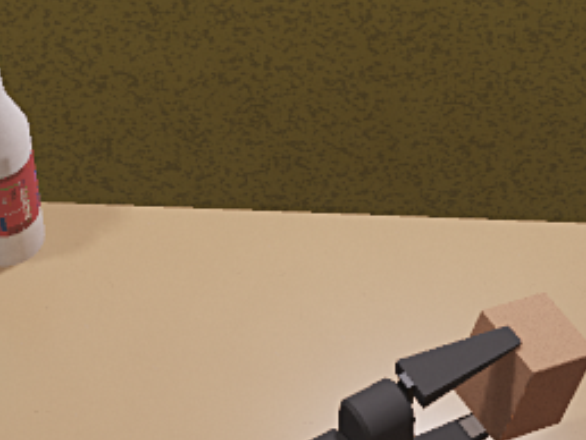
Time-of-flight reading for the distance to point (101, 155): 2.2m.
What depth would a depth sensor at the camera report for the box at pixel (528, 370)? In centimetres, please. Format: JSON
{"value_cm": 151}
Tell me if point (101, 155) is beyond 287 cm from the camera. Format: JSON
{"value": false}
